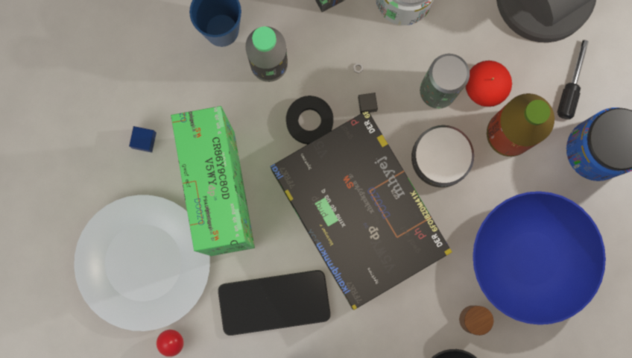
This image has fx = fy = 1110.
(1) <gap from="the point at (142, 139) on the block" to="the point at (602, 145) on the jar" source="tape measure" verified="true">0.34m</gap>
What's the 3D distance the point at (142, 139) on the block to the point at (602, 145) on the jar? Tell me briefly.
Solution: From what you told me, 0.34m.
